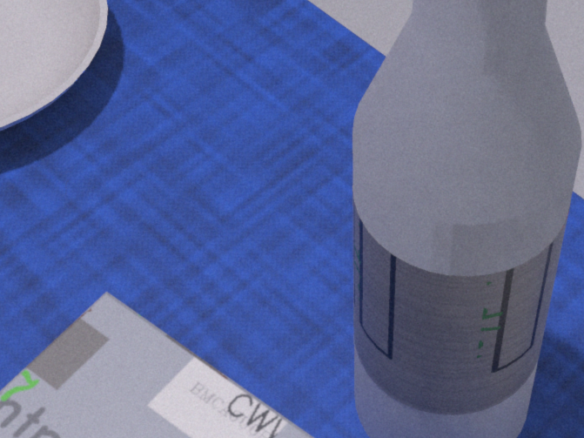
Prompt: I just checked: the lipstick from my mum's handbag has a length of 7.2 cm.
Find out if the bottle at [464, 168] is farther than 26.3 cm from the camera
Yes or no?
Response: yes

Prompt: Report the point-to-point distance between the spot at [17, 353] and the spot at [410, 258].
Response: Estimated: 18.2 cm.

